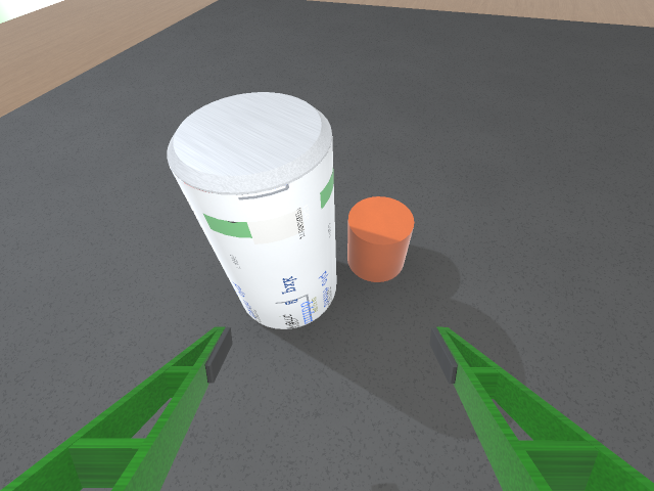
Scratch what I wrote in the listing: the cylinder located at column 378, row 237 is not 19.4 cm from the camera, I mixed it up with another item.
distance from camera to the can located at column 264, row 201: 11.2 cm
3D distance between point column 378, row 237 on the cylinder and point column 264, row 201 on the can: 9.5 cm
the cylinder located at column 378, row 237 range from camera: 19.1 cm
